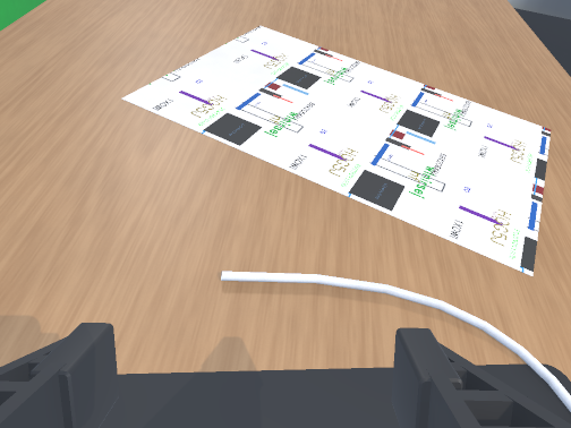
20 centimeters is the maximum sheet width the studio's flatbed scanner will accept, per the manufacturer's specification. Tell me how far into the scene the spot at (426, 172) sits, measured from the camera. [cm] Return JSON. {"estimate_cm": 34.1}
